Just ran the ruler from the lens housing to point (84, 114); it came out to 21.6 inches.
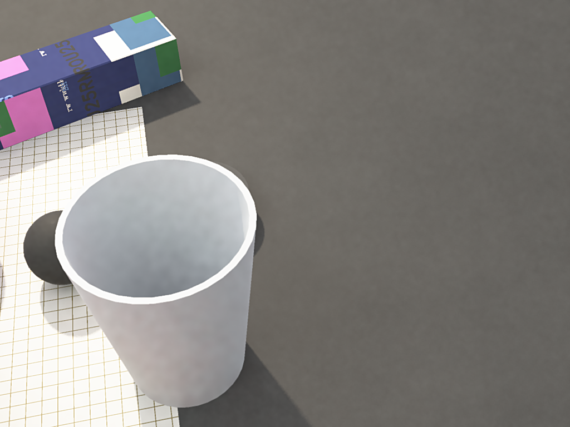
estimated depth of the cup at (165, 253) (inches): 15.7
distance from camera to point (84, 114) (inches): 21.6
